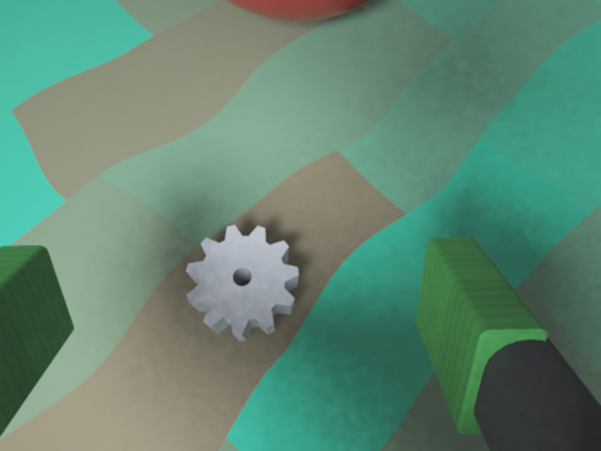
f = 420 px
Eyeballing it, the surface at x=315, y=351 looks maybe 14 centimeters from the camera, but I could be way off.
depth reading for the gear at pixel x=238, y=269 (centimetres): 15
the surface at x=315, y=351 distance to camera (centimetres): 16
